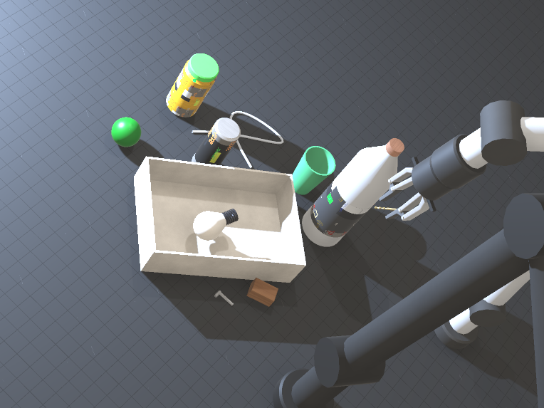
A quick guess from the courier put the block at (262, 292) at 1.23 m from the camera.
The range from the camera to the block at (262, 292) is 2.06 m.
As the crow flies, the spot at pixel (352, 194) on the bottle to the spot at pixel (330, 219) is 0.09 m.
